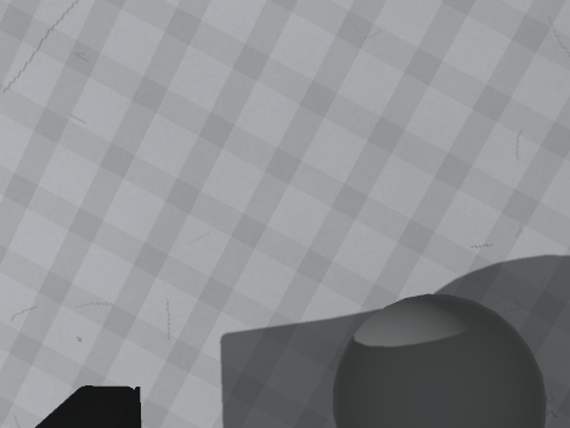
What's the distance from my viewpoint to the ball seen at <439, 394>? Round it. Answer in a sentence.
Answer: It's 0.11 metres away.
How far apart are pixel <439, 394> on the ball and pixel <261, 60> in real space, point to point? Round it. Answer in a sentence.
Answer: They're about 0.06 metres apart.
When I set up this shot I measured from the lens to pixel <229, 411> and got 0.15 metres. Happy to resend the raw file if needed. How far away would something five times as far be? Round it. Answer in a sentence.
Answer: That would be 0.75 metres.
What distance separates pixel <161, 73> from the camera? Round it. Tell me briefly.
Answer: 0.14 metres.
